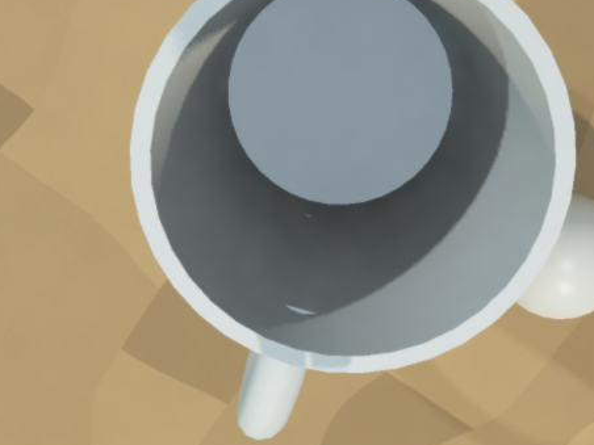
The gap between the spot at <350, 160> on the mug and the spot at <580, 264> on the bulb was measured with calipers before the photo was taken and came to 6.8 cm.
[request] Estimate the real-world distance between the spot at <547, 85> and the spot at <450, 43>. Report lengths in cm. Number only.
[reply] 7.9
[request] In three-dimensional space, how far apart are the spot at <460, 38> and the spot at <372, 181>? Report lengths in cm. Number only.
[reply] 5.8
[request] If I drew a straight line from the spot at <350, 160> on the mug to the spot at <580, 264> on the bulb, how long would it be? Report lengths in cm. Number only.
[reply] 6.8
